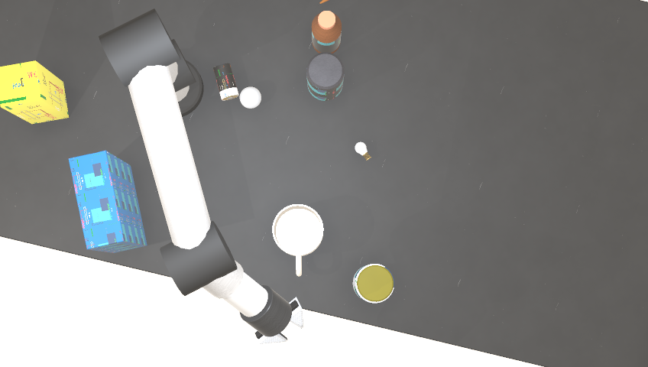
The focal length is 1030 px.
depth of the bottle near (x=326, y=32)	6 feet.
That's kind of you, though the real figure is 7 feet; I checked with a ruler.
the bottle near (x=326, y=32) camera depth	7 feet.
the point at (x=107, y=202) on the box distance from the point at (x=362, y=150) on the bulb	2 feet.
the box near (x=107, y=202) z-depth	7 feet.
